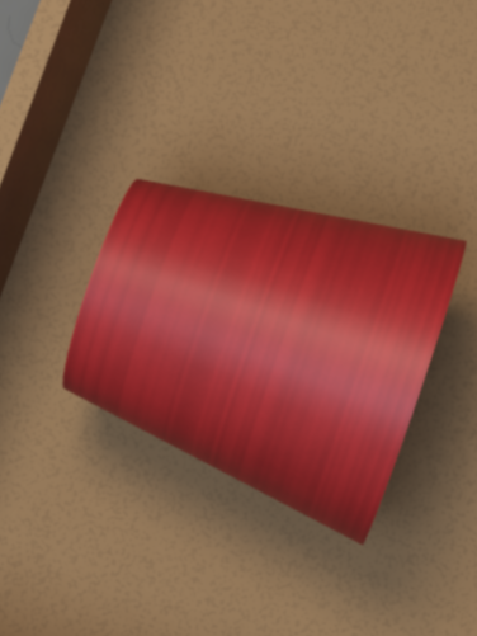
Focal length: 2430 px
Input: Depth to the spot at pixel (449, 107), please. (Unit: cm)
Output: 71.4
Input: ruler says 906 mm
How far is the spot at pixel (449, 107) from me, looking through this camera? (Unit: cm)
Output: 90.6
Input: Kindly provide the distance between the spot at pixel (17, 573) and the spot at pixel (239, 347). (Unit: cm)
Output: 14.4
